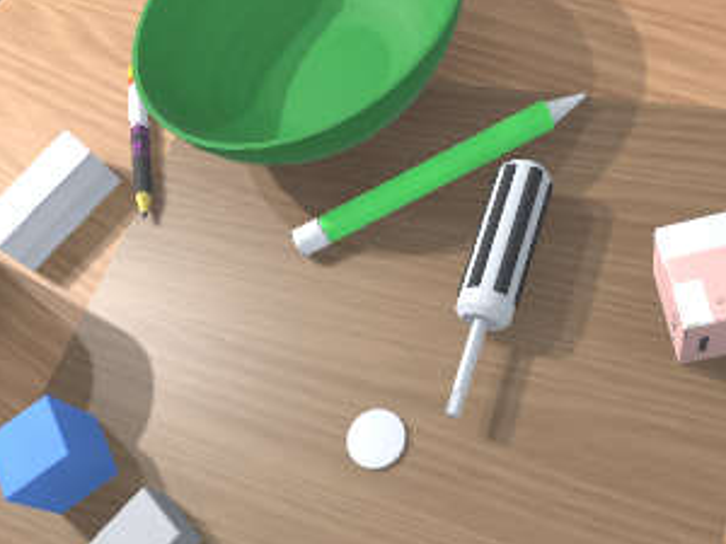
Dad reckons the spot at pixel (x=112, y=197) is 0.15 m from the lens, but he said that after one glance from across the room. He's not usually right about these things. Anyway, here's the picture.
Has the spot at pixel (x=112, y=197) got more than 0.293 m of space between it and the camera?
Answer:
yes
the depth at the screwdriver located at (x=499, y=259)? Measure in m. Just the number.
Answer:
0.285
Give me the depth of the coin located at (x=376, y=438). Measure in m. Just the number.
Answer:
0.288
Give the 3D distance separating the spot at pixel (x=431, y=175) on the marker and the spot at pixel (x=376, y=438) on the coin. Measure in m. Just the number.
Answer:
0.122
